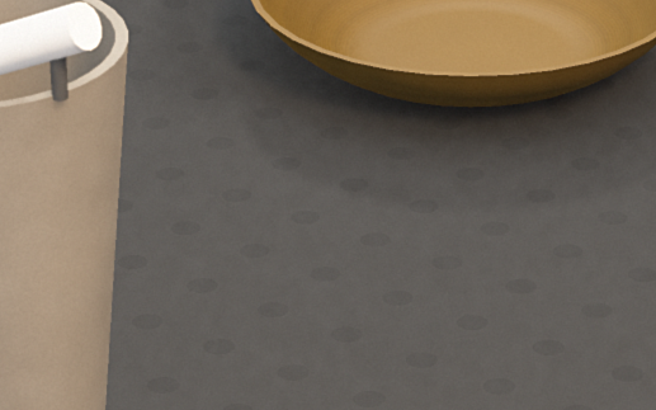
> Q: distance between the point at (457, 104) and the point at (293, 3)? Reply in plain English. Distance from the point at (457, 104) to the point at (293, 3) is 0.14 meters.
A string stretched from the point at (457, 104) to the point at (293, 3) would measure 0.14 meters.
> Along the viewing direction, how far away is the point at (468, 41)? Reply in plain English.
Relative to the camera, the point at (468, 41) sits at a depth of 1.871 meters.
